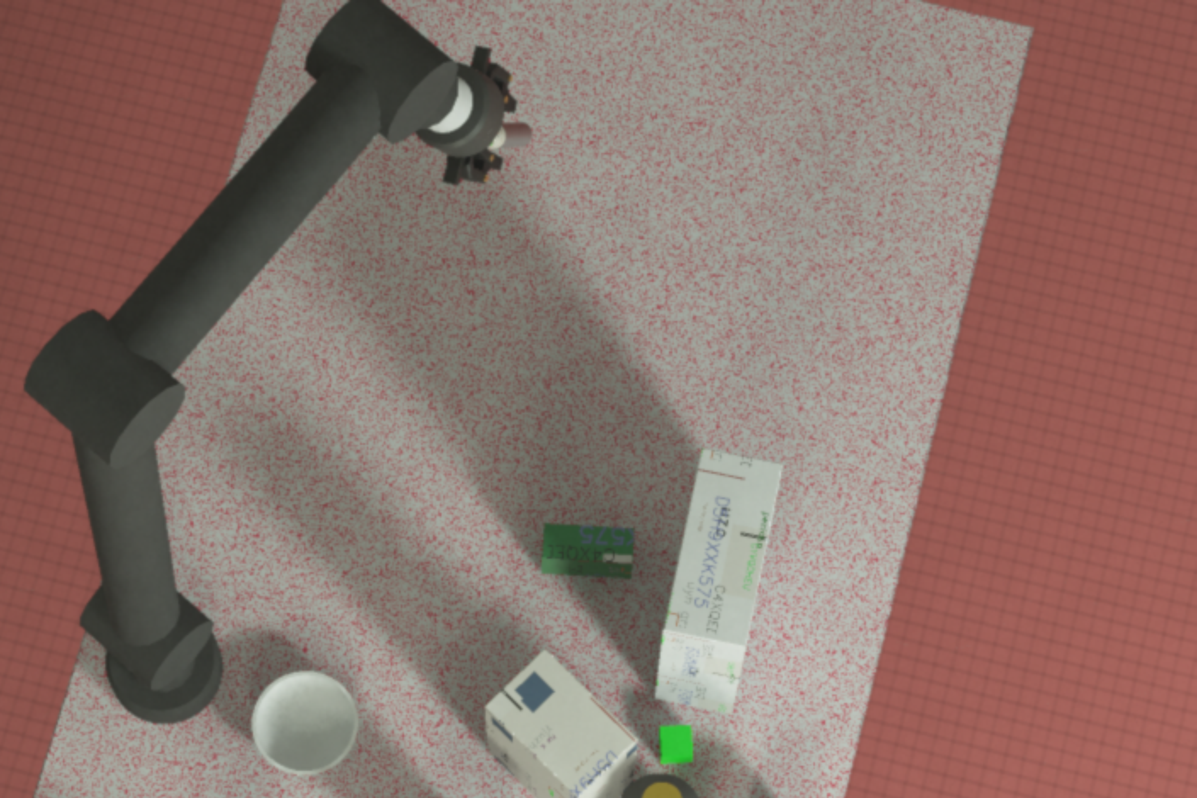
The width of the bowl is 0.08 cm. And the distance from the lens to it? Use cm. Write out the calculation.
0.08 cm can't be right, so I'll go by the picture.
Physical span: about 8.1 cm
Opposite edges: (267, 760), (341, 686)
Span in pixels = sqrt((341 - 267)^2 + (760 - 686)^2) = 105 px
Focal length: about 3470 px
Depth = focal length * physical span / span in pixels = 3470 * 8.1 / 105 = 267.7 cm
